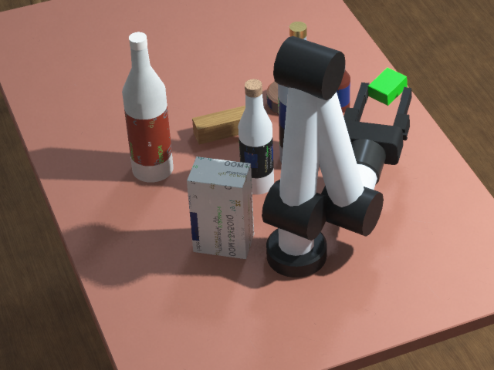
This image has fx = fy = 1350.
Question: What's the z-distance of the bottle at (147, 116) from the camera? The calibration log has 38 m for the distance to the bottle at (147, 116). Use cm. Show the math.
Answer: 38 m can't be right, so I'll go by the picture.
Actual size ≈ 7.4 cm
Edge pixels: (124, 109), (166, 104)
Size in pixels = √((166 − 124)² + (109 − 104)²) = 42 px
Distance from the camera = focal length × actual size ÷ size in pixels = 1350 × 7.4 ÷ 42 = 237.9 cm
